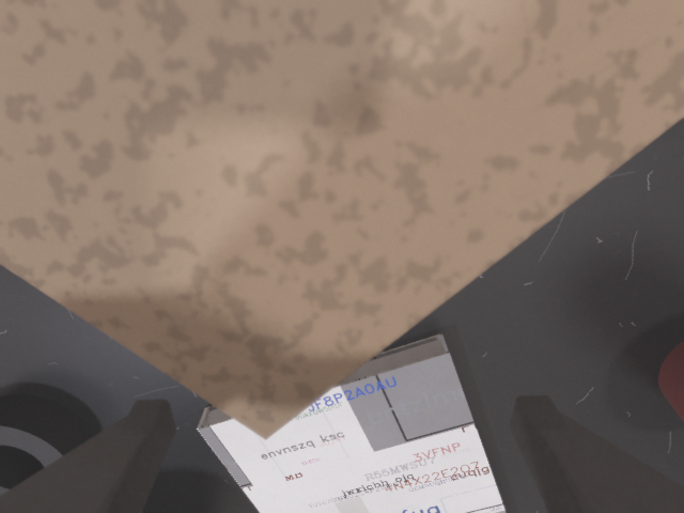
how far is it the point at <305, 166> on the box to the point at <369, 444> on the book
Approx. 167 mm.
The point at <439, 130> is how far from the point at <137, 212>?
Approx. 50 mm.
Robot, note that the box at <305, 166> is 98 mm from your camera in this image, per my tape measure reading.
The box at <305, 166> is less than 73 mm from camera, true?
Nope.
